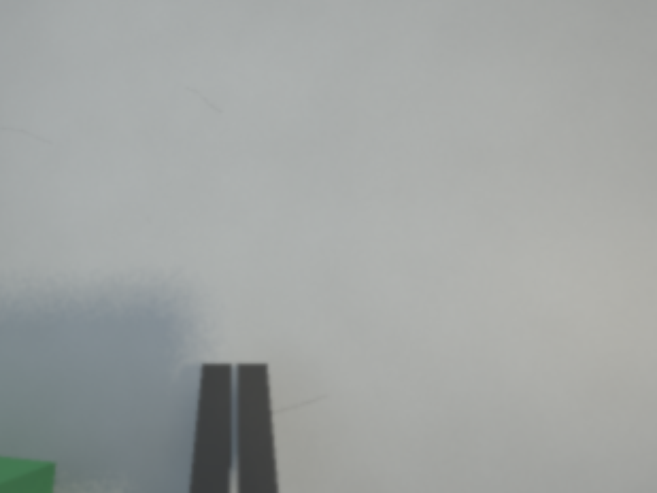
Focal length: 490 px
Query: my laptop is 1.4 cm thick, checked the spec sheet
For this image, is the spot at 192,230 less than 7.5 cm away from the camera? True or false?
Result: False.
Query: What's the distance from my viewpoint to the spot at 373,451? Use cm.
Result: Around 8.4 cm.
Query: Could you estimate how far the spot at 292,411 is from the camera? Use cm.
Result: Around 8.6 cm.
